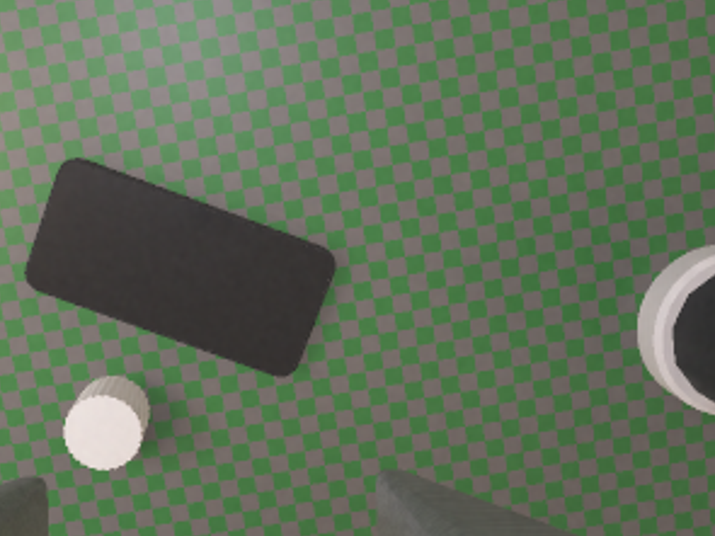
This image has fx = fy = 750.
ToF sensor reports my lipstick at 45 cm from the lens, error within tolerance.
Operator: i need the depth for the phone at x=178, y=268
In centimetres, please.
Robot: Along the camera's viewing axis, the phone at x=178, y=268 is 38.6 cm out.
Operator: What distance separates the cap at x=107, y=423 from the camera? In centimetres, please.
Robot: The z-distance from the camera to the cap at x=107, y=423 is 37.5 cm.
